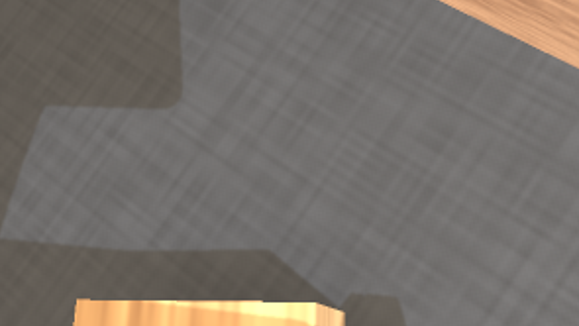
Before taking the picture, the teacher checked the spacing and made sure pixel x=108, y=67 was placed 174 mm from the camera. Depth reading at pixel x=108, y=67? 174 mm.
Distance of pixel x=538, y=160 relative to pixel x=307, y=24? 64 mm.
